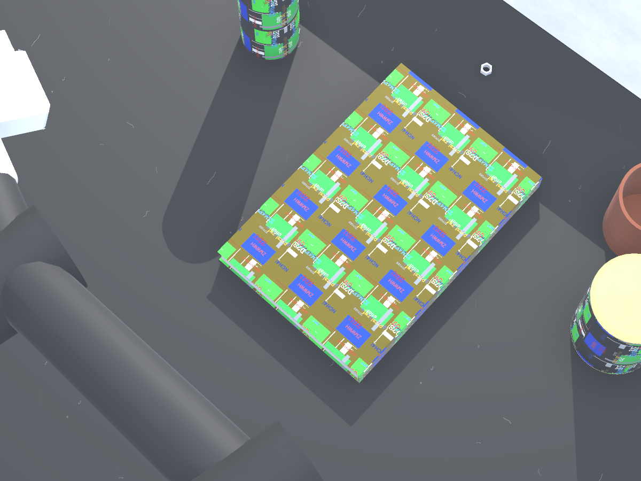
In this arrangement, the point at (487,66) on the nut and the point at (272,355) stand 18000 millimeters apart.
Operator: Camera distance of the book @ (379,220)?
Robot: roughly 1317 millimeters
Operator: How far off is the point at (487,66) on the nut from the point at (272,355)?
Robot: That 18000 millimeters doesn't fit this picture. I'd estimate 329 millimeters.
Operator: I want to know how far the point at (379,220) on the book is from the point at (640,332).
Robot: roughly 249 millimeters
